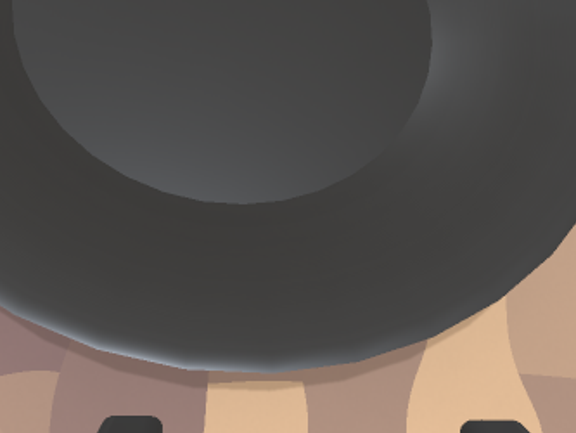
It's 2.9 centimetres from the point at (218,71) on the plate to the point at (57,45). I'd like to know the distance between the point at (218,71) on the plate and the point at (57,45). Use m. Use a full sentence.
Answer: Taking depth into account, the point at (218,71) on the plate and the point at (57,45) are 0.029 m apart.
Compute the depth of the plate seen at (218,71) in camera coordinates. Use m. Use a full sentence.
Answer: The z-distance from the camera to the plate seen at (218,71) is 0.14 m.
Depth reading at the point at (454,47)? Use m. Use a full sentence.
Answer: The camera sees the point at (454,47) at a depth of 0.15 m.
